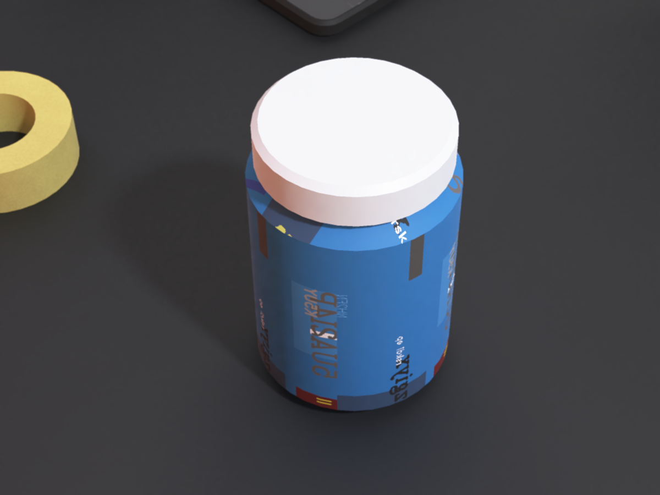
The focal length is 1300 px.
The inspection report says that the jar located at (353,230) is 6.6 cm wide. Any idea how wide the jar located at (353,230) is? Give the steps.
True span ~ 6.6 cm, as given
So the width is 6.6 cm.
